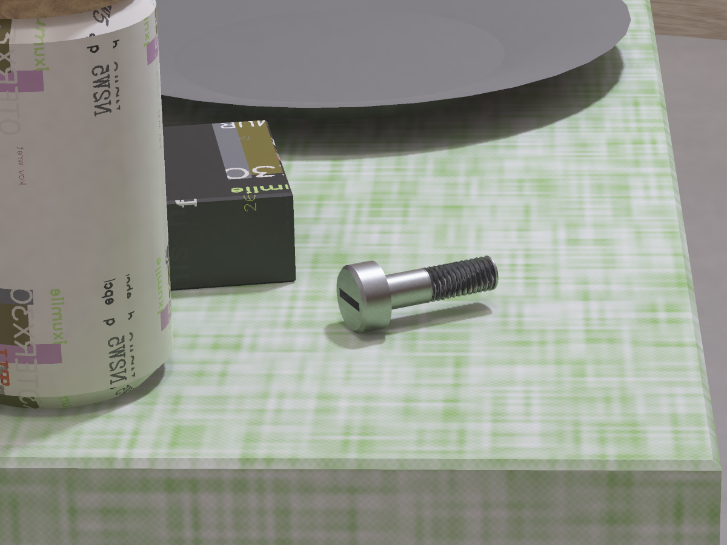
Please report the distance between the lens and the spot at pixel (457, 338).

75.5 centimetres

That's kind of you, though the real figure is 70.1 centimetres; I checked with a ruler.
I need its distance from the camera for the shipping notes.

70.1 centimetres

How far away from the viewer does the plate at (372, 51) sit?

92.2 centimetres

